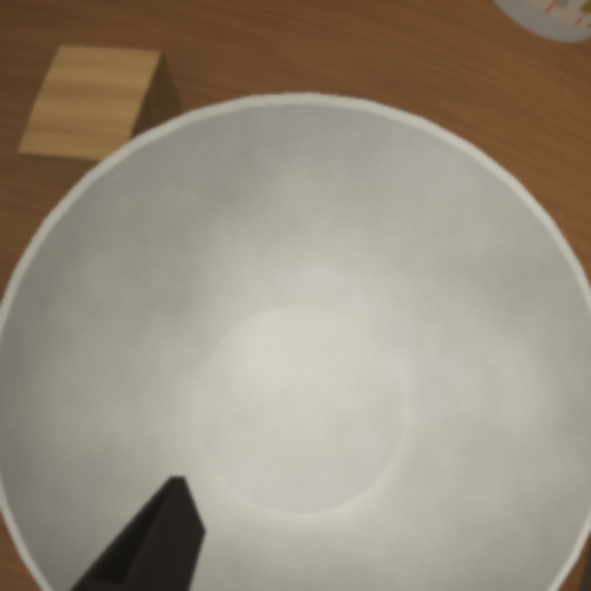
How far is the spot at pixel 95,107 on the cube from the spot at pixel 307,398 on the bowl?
11.6 centimeters
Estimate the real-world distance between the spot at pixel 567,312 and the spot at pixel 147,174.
12.1 centimeters
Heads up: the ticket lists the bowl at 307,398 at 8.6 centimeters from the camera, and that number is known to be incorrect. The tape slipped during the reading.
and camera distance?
16.1 centimeters
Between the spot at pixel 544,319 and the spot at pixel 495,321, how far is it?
1.7 centimeters
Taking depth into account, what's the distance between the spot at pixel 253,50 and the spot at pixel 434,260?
10.9 centimeters
